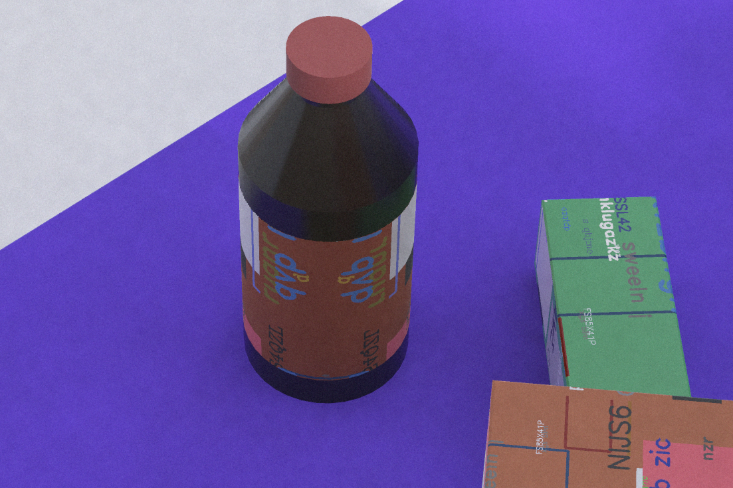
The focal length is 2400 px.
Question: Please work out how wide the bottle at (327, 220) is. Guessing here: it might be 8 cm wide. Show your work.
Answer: Depth ≈ 87.4 cm
Endpoints: (239, 209), (415, 209)
Size in the image = 415 - 239 = 176 px
Physical size = depth · size in the image / focal length = 87.4 · 176 / 2400 = 6.4 cm
